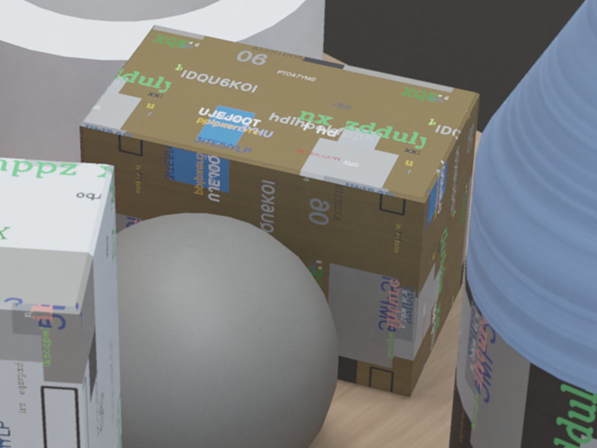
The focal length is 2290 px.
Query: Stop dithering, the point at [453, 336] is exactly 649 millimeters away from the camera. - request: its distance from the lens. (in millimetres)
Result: 649 millimeters
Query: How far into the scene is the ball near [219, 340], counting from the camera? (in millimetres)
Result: 546 millimeters
